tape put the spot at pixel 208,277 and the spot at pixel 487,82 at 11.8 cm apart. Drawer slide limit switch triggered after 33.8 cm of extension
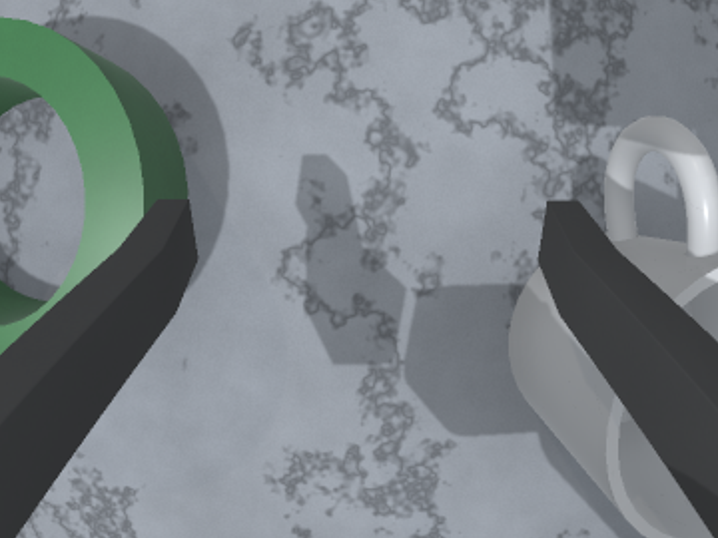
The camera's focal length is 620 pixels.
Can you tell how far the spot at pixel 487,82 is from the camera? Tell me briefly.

Depth: 20.5 cm.

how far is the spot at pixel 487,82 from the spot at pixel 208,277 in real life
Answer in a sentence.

It comes to 11.8 cm.

